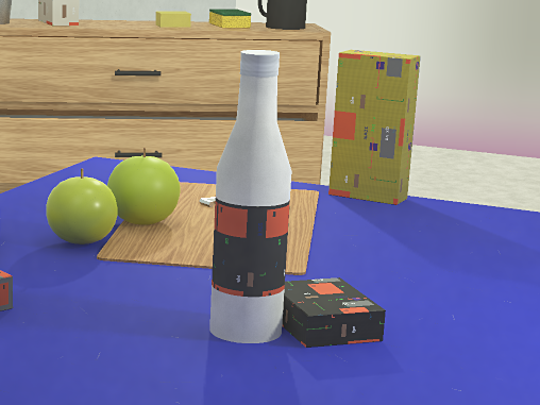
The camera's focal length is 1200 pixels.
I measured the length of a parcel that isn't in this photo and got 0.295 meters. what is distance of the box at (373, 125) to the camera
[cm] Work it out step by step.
Actual size ~ 17.5 cm
Opposite edges: (366, 200), (379, 52)
Size in the image = sqrt((379 - 366)**2 + (200 - 52)**2) = 149 px
Depth = focal length * actual size / size in the image = 1200 * 17.5 / 149 = 140.9 cm
